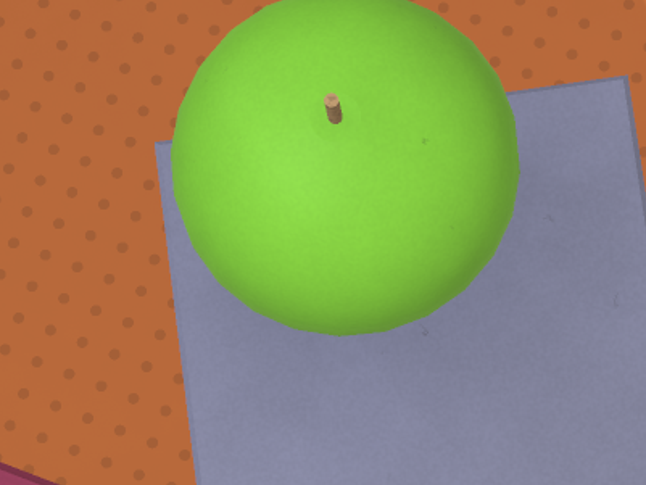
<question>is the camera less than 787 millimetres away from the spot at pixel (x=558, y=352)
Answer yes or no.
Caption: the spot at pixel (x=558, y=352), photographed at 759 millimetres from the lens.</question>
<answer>Yes</answer>
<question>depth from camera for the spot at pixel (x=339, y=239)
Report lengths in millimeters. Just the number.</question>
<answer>717</answer>
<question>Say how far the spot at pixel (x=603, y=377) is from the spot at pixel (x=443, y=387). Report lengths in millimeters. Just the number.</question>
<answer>27</answer>
